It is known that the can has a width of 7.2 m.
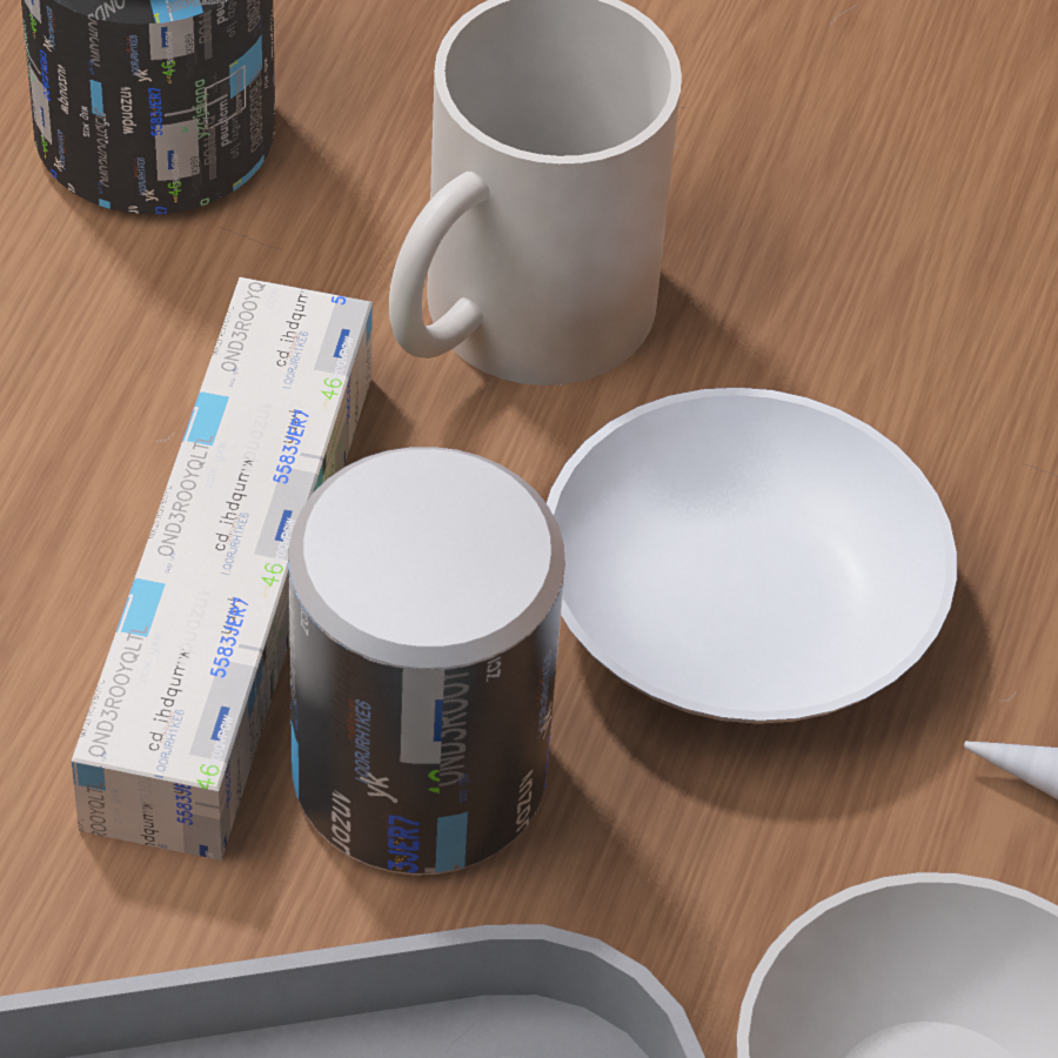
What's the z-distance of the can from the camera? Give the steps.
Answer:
7.2 m can't be right, so I'll go by the picture.
Actual size ≈ 7.2 cm
Edges: (290, 660), (556, 660)
Apparent size = 556 - 290 = 266 px
Focal length ≈ 3560 px
Depth = focal length * actual size / apparent size = 3560 * 7.2 / 266 = 96.4 cm
